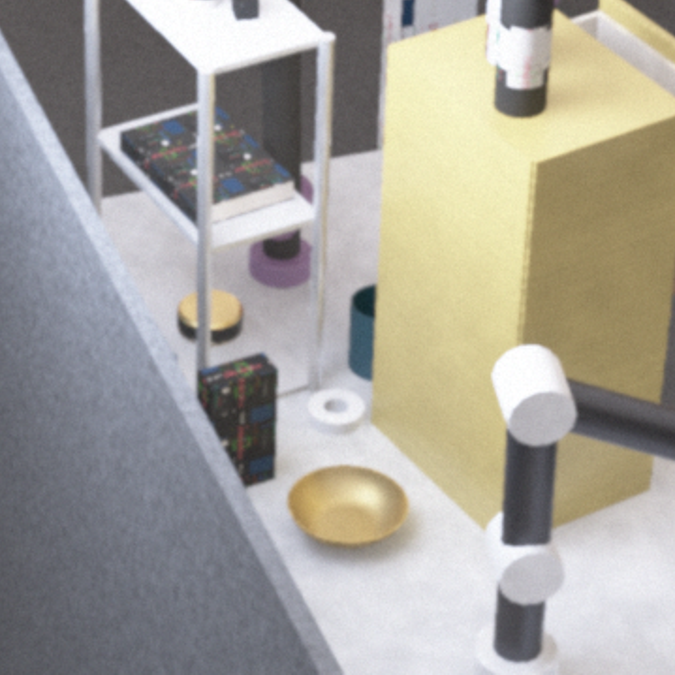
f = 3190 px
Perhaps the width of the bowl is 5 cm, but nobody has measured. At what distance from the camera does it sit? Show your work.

Physical span: about 14.3 cm
Opposite edges: (288, 506), (408, 506)
Span in the image = 408 - 288 = 120 px
Distance = focal length * physical span / span in the image = 3190 * 14.3 / 120 = 380.1 cm
